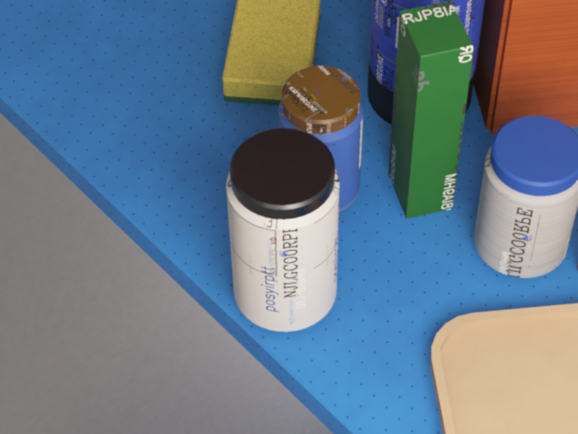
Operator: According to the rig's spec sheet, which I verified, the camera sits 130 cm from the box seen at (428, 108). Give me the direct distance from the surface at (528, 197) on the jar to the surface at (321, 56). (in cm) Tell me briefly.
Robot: I get 37 centimeters.
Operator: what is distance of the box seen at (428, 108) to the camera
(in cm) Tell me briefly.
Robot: 130 centimeters.
